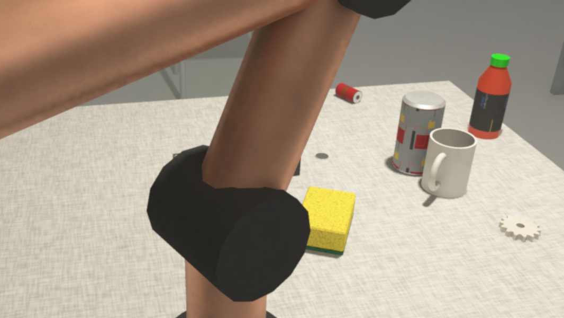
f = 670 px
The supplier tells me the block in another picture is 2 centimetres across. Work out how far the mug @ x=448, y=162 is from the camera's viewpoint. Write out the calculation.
True span ≈ 6.6 cm
Opposite edges: (426, 158), (470, 167)
Span in the image = sqrt((470 - 426)^2 + (167 - 158)^2) = 45 px
Depth = focal length * true span / span in the image = 670 * 6.6 / 45 = 98.3 cm
